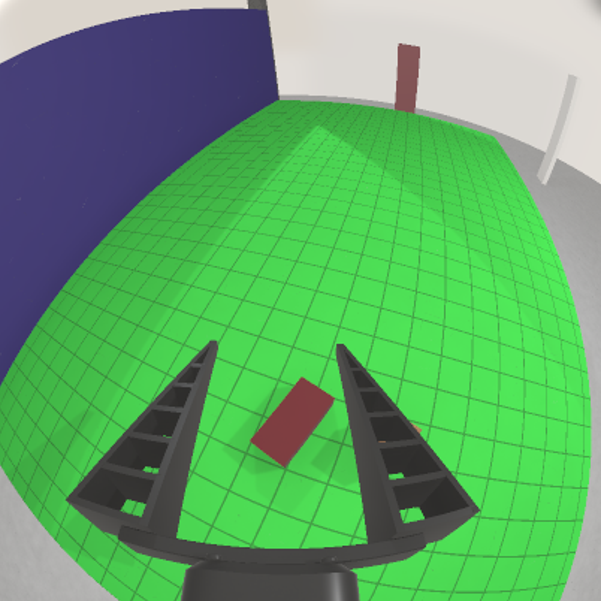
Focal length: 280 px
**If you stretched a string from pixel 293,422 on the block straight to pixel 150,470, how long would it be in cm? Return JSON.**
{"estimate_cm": 15.8}

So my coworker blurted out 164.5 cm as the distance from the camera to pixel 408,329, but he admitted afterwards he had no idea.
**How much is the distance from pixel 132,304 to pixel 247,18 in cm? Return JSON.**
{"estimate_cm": 96.3}

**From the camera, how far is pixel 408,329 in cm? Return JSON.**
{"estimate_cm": 30.6}

